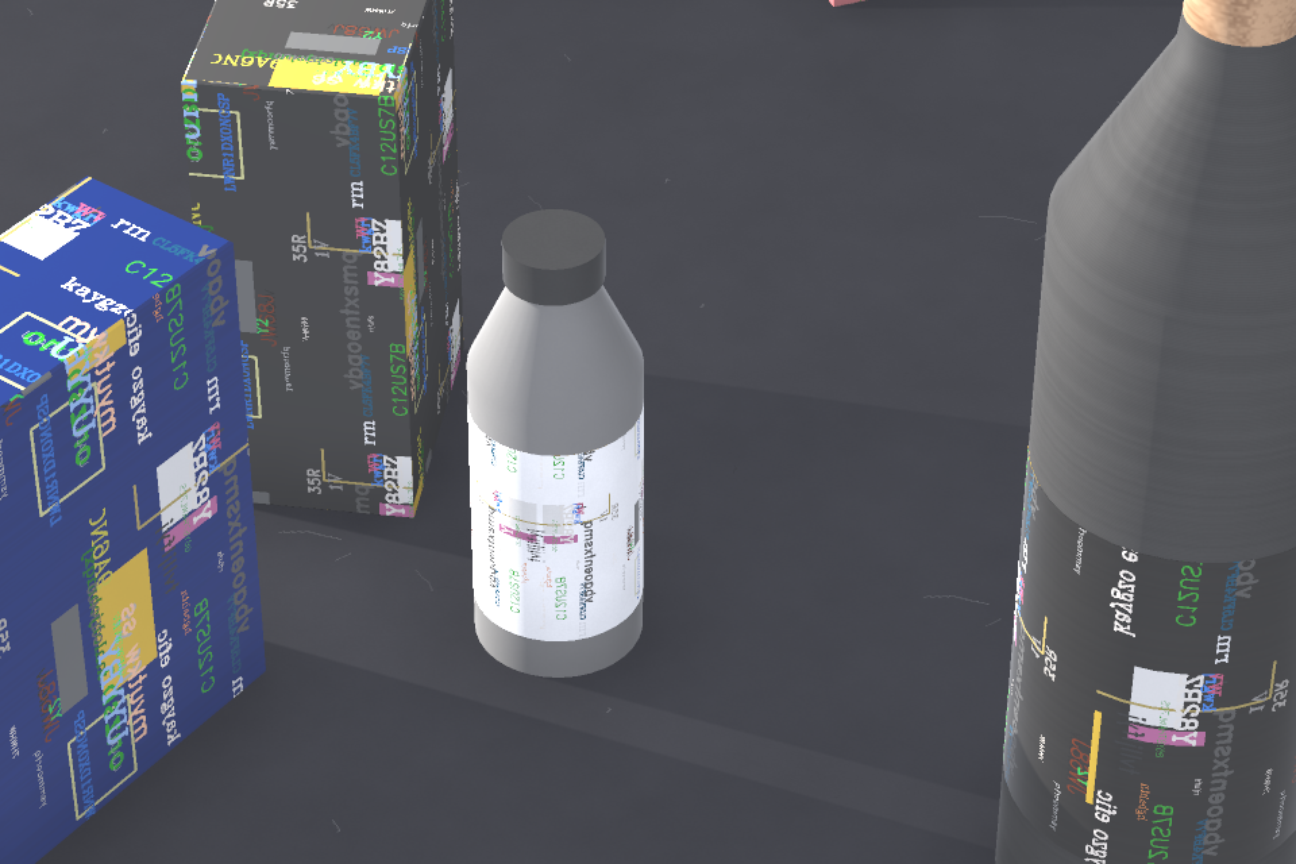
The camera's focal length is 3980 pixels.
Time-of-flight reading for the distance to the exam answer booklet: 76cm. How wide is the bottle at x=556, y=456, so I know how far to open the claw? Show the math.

Distance from the camera: about 118.7 cm
Endpoints: (469, 443), (643, 443)
Apparent span = 643 - 469 = 174 px
Physical span = distance from the camera * apparent span / focal length = 118.7 * 174 / 3980 = 5.2 cm
